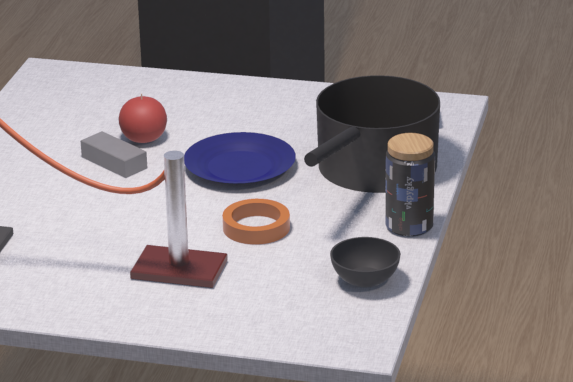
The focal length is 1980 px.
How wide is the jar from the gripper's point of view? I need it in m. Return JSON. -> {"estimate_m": 0.07}
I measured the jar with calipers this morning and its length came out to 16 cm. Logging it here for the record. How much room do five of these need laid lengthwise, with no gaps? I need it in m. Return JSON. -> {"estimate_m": 0.8}
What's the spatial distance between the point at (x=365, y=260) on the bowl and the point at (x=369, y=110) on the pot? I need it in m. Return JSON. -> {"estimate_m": 0.44}
